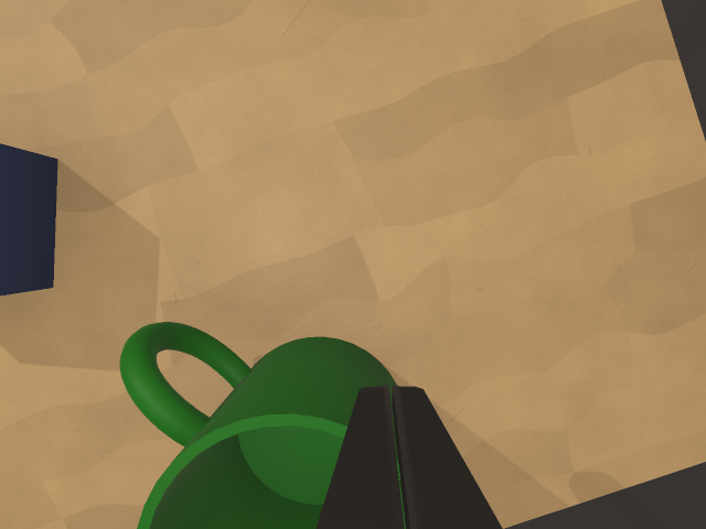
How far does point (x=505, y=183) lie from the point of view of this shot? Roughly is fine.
About 19 cm.

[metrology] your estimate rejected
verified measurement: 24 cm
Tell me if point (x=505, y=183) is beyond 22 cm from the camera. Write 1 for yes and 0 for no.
1

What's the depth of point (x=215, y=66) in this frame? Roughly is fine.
About 24 cm.

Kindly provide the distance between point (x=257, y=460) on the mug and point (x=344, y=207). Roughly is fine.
About 15 cm.

